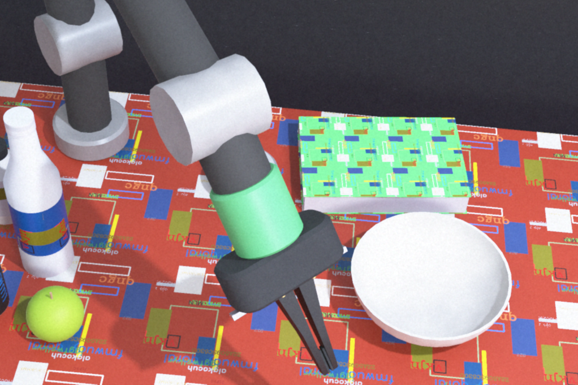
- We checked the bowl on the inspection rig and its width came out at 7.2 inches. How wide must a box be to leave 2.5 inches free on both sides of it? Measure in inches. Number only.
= 12.2
